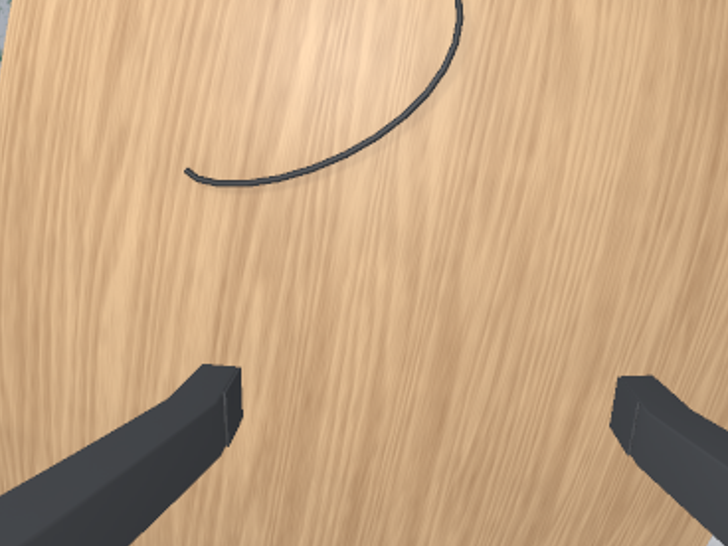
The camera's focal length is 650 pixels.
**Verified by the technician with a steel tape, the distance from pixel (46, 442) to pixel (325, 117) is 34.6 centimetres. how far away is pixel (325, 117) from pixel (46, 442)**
It's 34.6 centimetres.

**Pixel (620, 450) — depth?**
47 centimetres from the camera.

